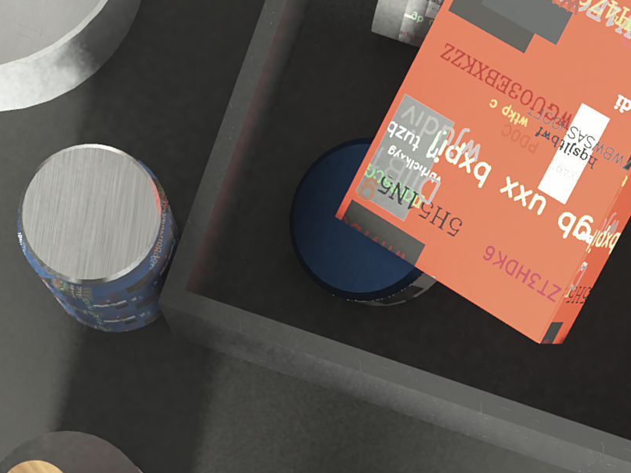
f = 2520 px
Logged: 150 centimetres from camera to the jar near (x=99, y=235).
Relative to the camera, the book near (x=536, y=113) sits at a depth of 153.9 centimetres.
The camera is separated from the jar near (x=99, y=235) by 150 centimetres.
